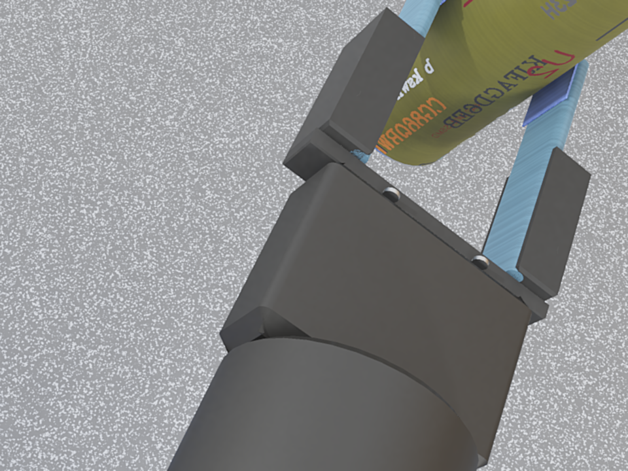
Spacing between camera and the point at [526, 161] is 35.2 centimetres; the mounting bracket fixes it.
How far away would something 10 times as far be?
352 centimetres
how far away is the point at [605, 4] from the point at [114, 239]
about 131.8 centimetres
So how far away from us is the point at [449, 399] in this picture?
about 27.7 centimetres
